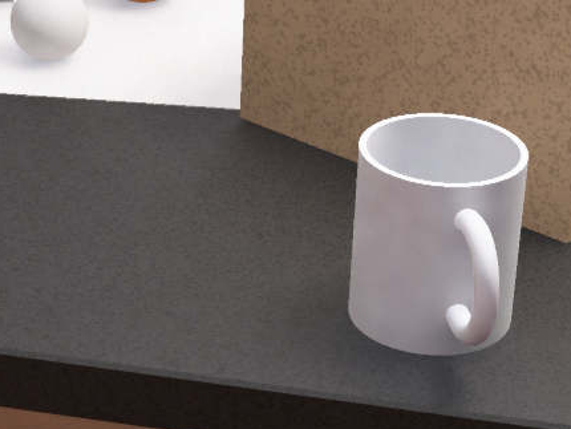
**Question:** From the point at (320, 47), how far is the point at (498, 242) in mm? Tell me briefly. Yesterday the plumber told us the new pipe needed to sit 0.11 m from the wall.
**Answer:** Around 201 mm, point to point.

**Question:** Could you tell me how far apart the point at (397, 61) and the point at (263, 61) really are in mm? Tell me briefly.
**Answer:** About 86 mm apart.

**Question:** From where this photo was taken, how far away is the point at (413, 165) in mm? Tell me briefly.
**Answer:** Its depth is about 867 mm.

